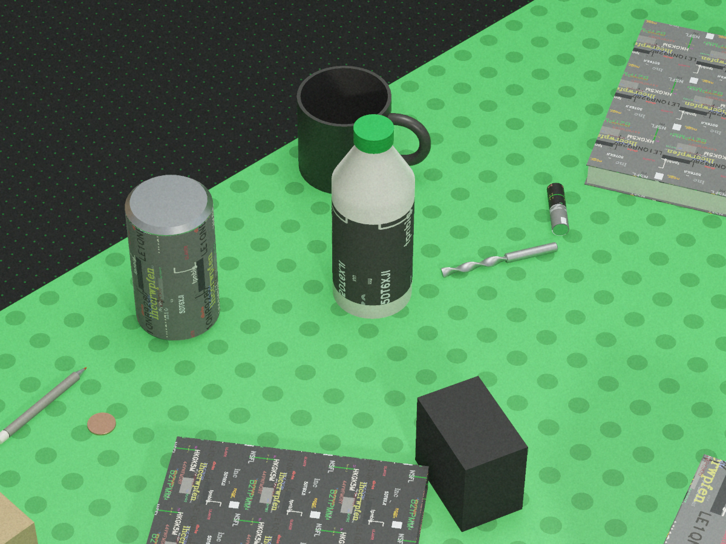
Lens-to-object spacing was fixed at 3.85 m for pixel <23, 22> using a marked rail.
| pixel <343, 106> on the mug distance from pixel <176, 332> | 0.34 m |
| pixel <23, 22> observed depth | 3.85 m |
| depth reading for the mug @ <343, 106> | 2.09 m |
